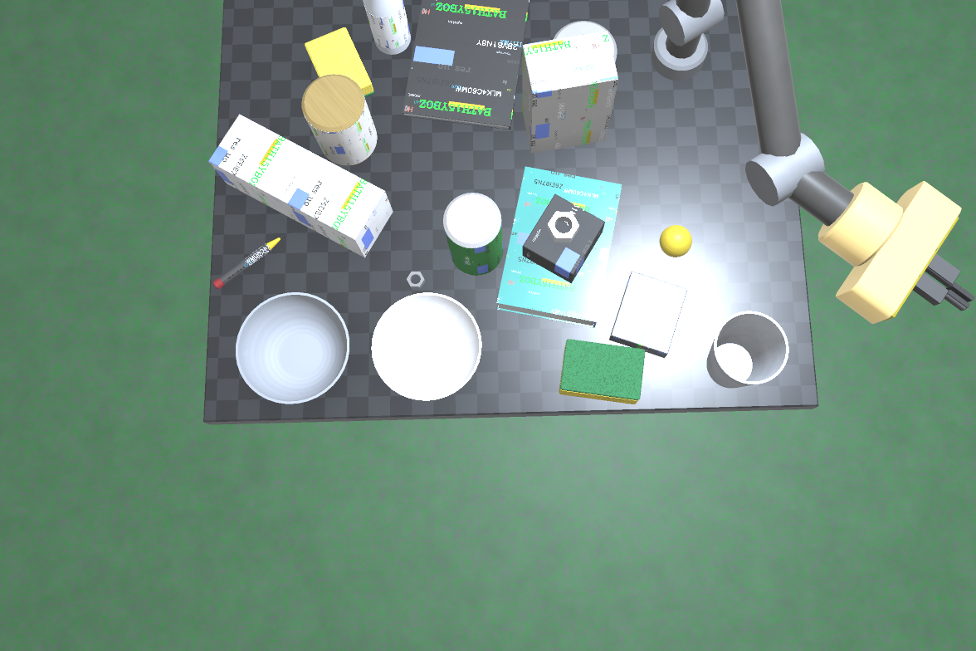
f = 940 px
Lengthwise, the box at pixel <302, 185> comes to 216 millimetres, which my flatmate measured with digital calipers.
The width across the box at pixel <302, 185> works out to 80 millimetres.
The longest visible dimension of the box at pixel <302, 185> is 216 millimetres.
